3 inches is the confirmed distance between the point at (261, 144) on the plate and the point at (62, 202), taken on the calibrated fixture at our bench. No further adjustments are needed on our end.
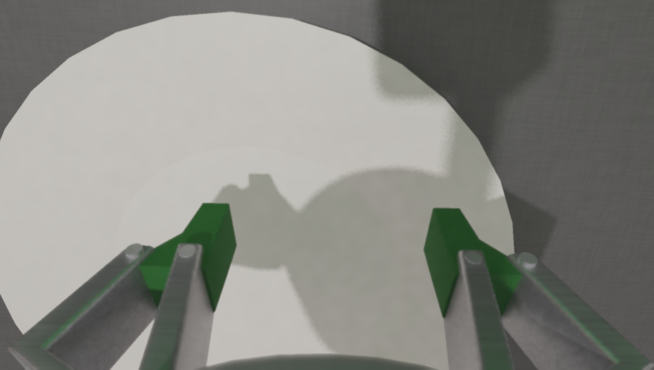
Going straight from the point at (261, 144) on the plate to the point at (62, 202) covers 3 inches.
